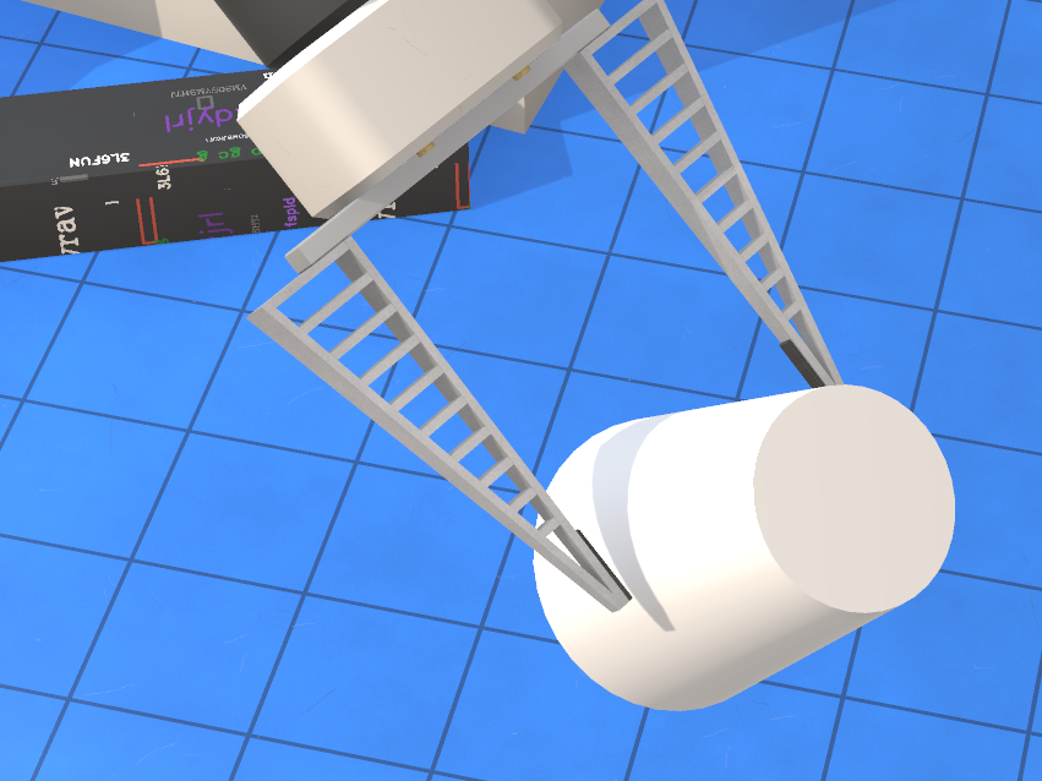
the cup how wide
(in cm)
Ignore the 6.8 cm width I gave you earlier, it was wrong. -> 7 cm
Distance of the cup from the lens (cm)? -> 75.4 cm
